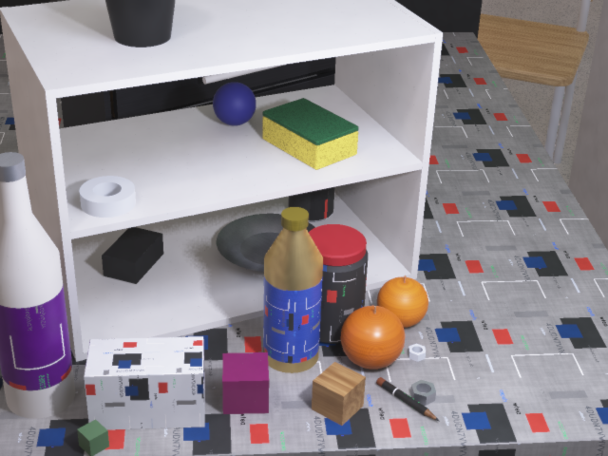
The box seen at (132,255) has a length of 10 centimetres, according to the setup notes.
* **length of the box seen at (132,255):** 10 centimetres
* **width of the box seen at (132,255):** 6.6 centimetres
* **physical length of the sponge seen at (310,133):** 14.1 centimetres
